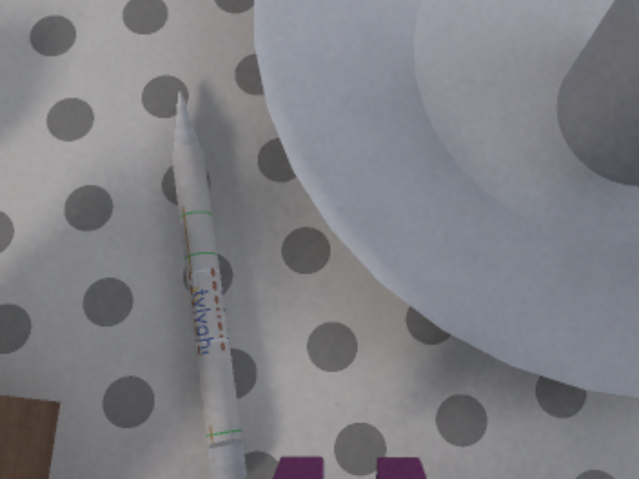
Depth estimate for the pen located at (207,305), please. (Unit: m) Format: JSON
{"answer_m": 0.15}
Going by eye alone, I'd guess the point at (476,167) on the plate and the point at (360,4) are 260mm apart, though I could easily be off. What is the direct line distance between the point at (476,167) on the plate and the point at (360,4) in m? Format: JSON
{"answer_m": 0.049}
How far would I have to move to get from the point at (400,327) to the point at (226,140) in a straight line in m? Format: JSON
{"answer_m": 0.063}
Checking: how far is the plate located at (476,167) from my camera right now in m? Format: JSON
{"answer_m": 0.162}
